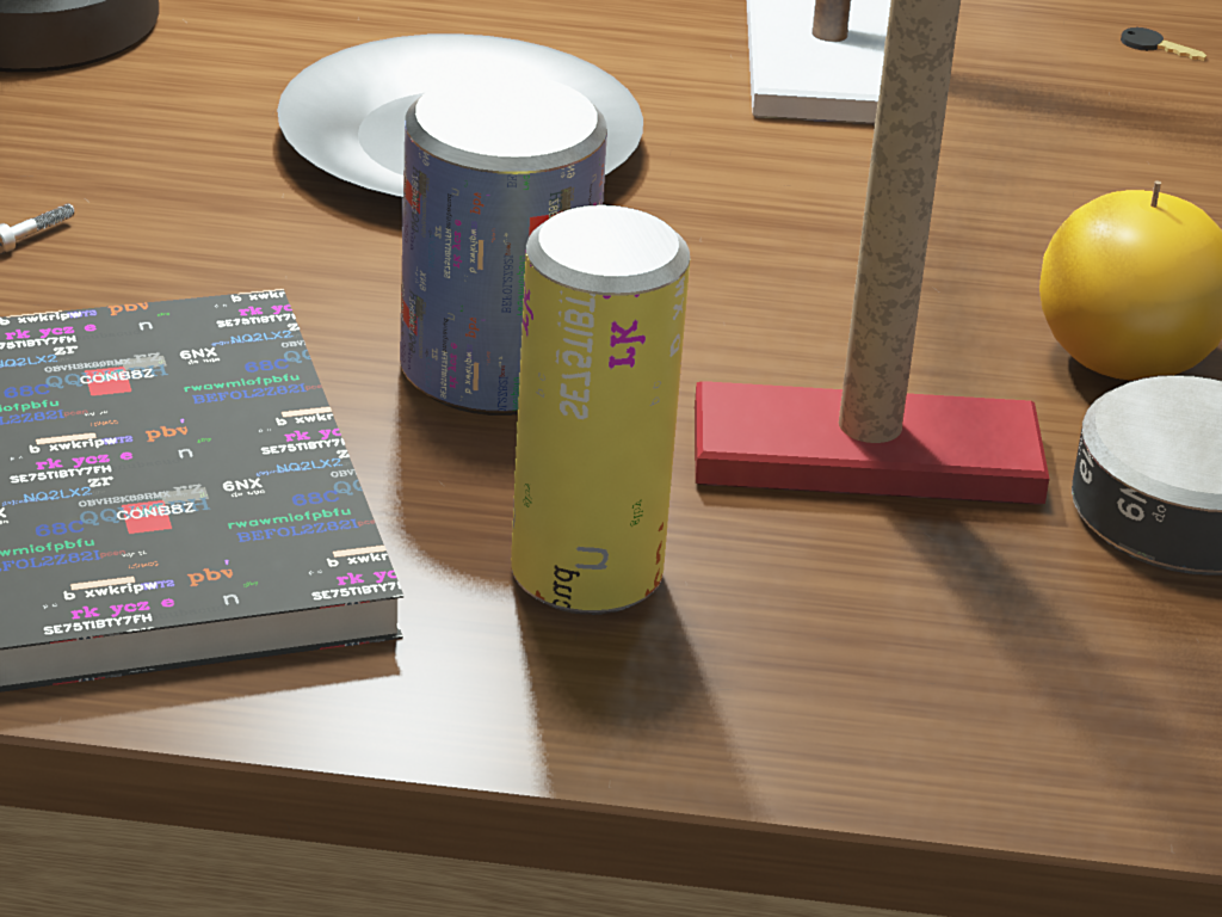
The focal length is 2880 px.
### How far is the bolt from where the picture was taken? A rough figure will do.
Approx. 117 cm

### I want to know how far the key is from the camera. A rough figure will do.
Approx. 138 cm

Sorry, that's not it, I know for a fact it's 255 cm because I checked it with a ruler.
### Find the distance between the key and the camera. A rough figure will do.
255 cm

